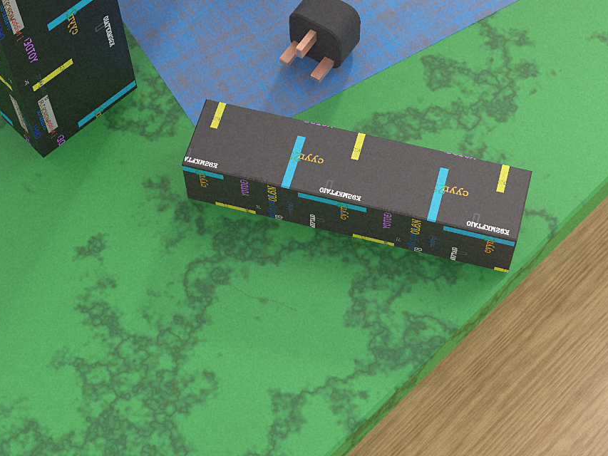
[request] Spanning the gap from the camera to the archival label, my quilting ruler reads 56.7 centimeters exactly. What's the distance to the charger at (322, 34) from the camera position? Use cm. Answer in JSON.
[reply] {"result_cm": 71.7}
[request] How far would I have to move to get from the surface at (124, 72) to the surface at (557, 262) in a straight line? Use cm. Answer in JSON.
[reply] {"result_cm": 99.4}
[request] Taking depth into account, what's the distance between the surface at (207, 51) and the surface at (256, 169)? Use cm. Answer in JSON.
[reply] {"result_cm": 11.8}
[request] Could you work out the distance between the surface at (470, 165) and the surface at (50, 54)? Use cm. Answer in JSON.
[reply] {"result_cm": 23.1}
